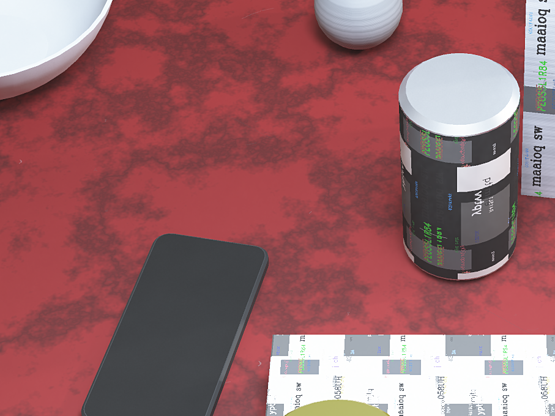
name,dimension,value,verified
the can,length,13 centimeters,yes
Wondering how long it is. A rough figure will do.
13 centimeters end to end.

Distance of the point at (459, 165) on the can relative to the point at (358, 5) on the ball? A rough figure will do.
It comes to 21 centimeters.

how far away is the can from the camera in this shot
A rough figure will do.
The camera is 106 centimeters from the can.

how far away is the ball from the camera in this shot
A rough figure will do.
It's 123 centimeters away.

